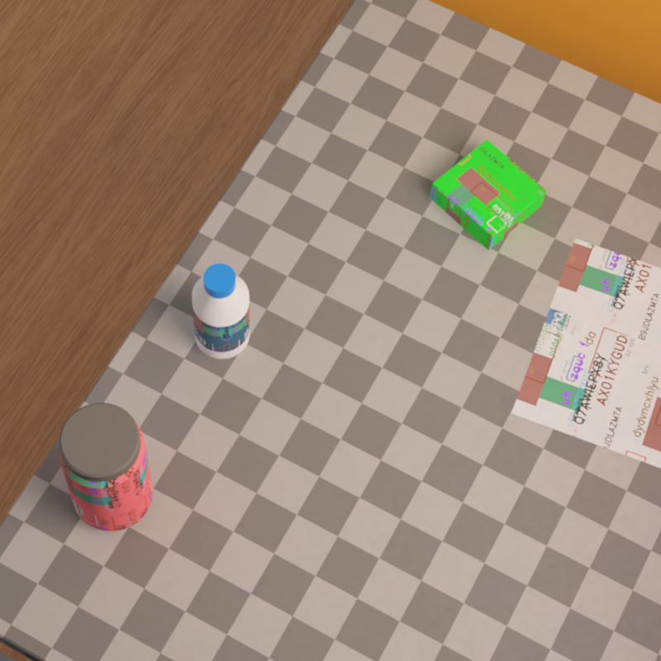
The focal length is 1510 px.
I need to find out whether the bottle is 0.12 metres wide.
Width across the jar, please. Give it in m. I'd estimate 0.07 metres.
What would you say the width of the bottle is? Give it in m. I'd put it at 0.05 metres.
